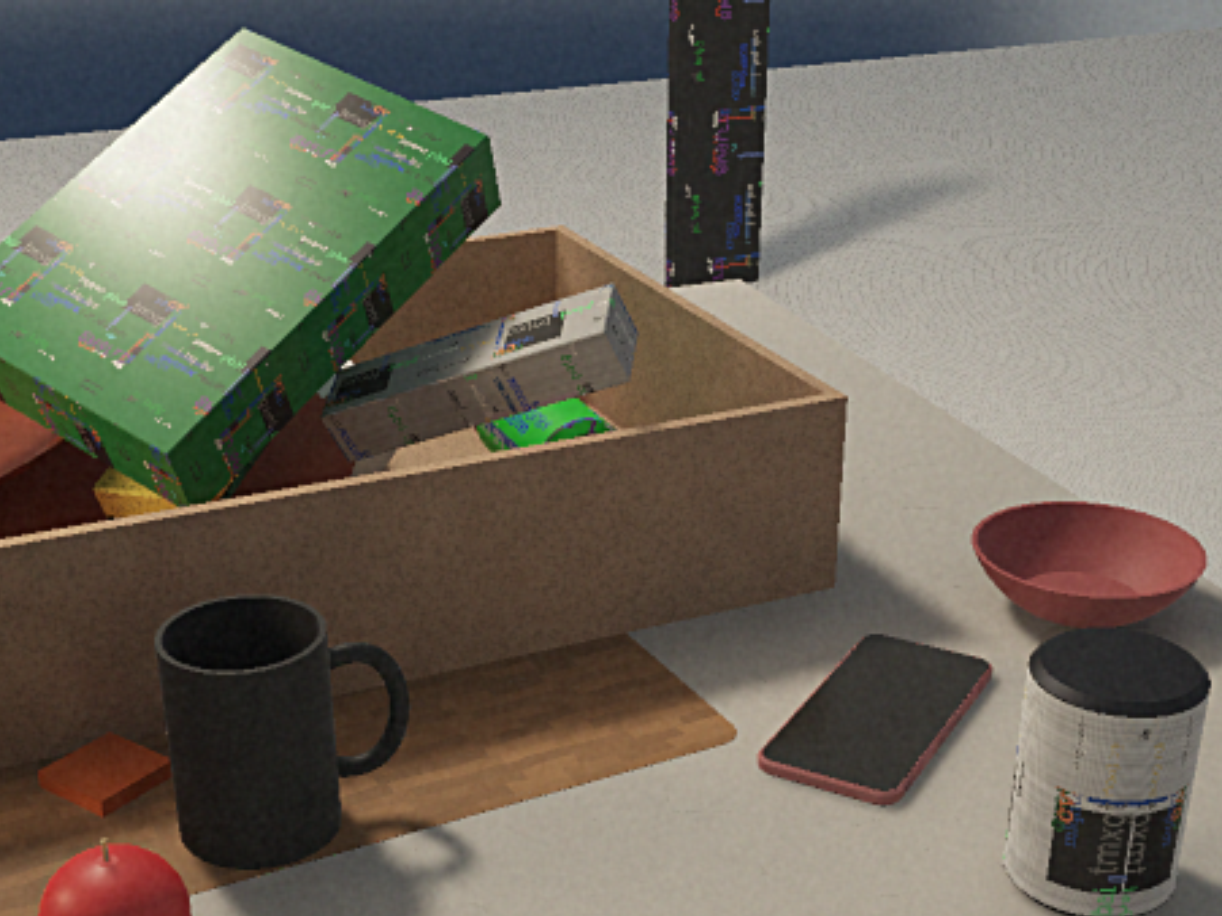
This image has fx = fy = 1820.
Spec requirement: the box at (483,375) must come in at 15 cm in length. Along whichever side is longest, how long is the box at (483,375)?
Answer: Roughly 18.9 cm
